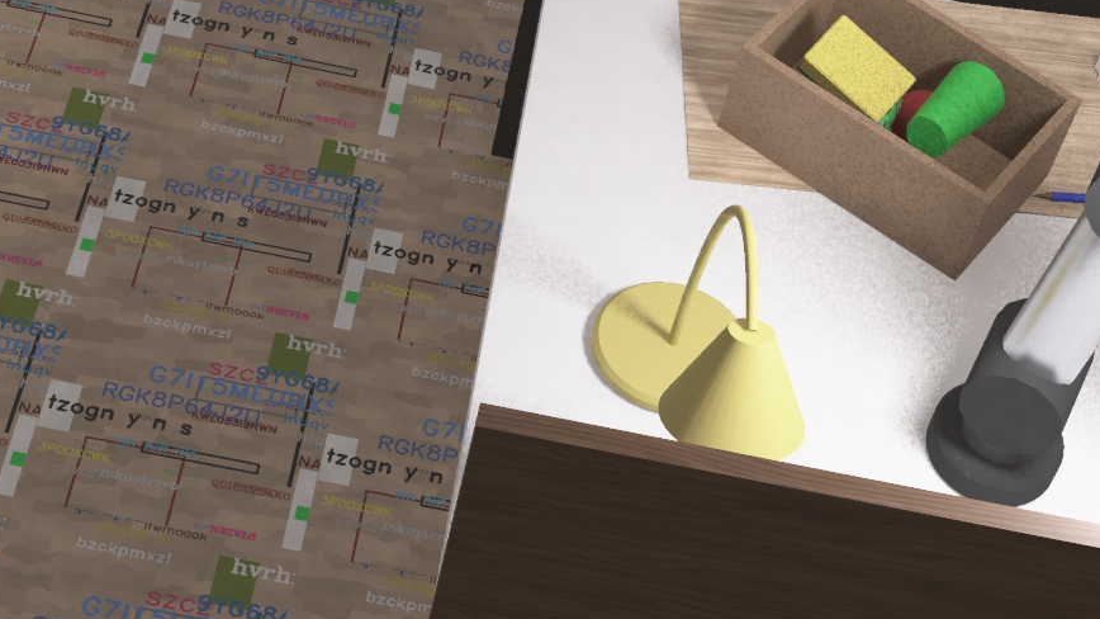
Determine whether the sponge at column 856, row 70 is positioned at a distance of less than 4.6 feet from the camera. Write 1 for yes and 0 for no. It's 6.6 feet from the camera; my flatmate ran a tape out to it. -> 0
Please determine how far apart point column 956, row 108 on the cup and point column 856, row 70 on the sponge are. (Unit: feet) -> Approximately 0.3 feet.
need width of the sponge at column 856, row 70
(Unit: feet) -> Approximately 0.2 feet.
